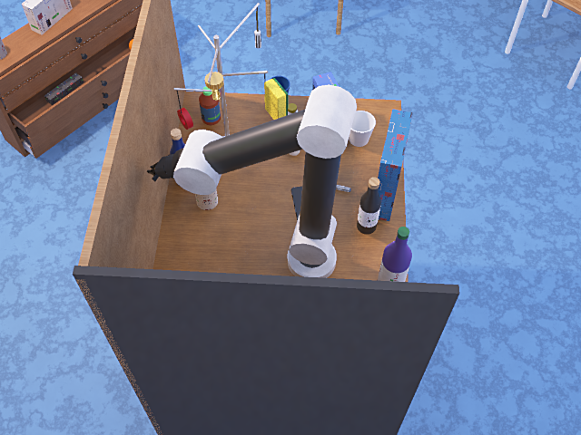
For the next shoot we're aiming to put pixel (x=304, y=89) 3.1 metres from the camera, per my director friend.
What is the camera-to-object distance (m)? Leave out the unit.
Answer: 3.71
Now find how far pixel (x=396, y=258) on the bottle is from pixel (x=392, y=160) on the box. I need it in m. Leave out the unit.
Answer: 0.28
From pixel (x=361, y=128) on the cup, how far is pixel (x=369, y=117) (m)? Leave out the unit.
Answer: 0.06
